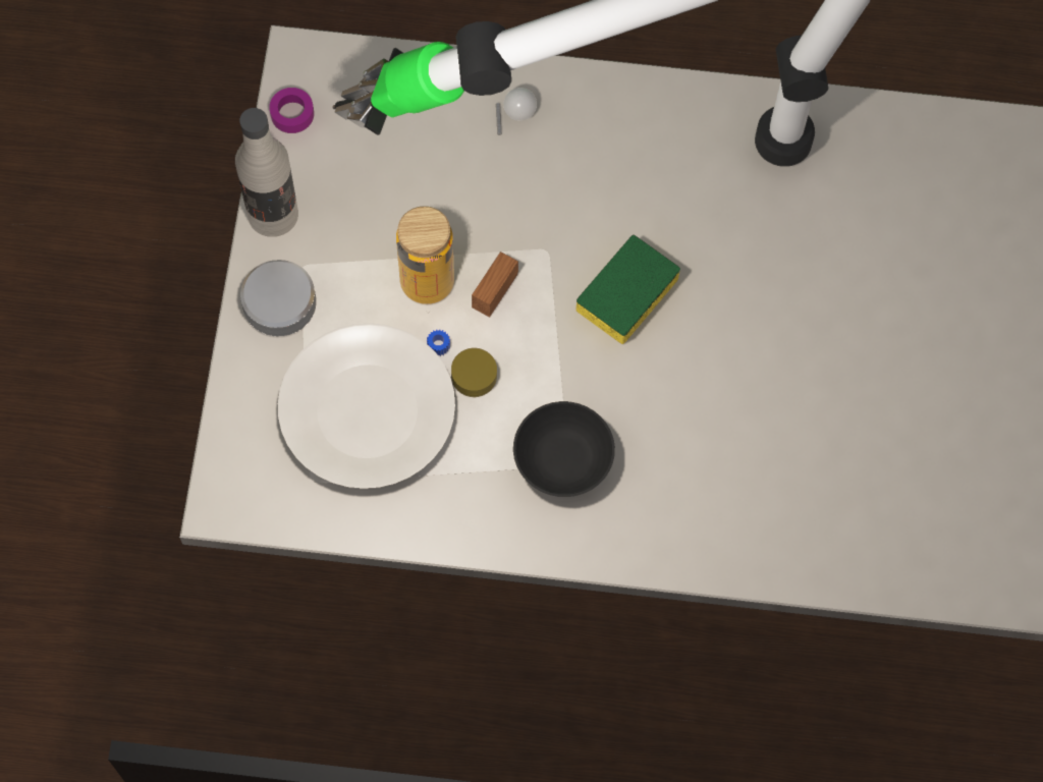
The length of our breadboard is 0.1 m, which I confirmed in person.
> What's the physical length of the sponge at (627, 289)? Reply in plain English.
The true length of the sponge at (627, 289), not its pixel size, is 0.12 m.
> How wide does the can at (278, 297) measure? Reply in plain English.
Measured across, the can at (278, 297) comes to 0.08 m.
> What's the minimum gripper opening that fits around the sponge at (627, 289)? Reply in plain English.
The true width of the sponge at (627, 289) is 0.08 m.
